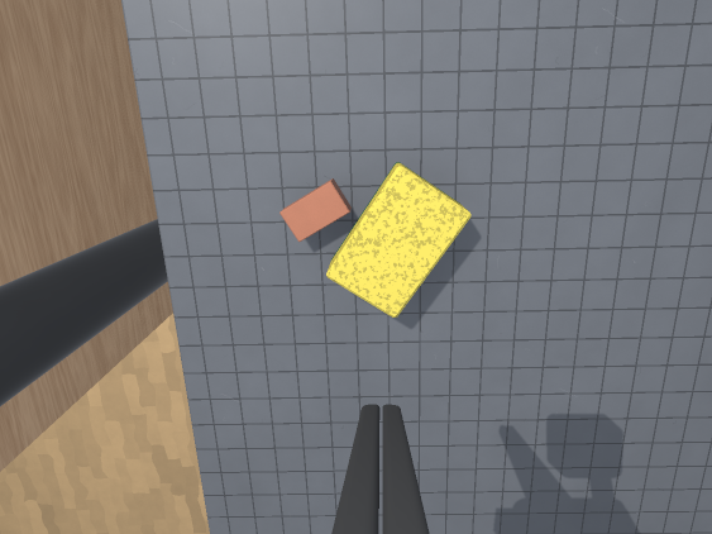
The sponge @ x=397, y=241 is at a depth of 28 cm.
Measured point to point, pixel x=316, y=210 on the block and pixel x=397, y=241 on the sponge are 6 cm apart.
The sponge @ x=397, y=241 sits 28 cm from the camera.
